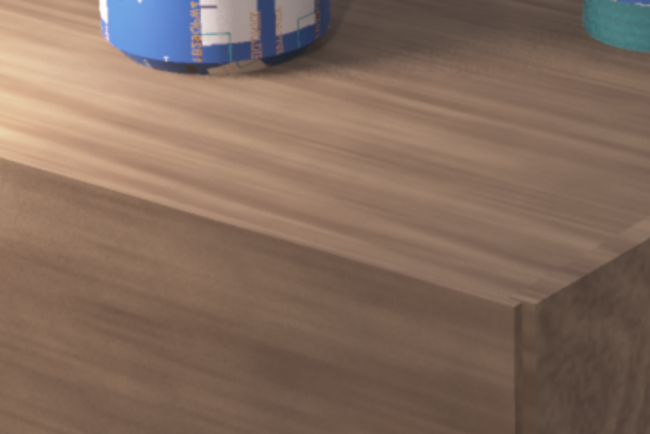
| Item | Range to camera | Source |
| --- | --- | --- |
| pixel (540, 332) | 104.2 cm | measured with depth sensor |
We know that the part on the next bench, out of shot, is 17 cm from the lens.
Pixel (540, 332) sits 104.2 cm from the camera.
